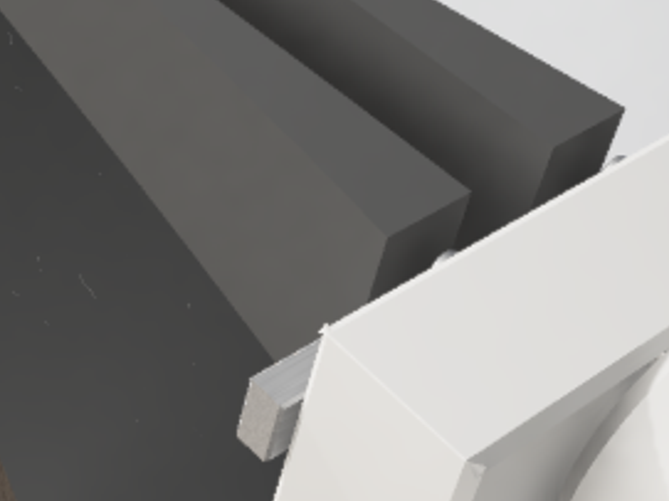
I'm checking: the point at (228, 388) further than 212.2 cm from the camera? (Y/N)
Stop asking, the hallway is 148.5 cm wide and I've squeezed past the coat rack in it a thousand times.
N

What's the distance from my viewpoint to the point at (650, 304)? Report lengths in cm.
Roughly 25.7 cm from the viewpoint.

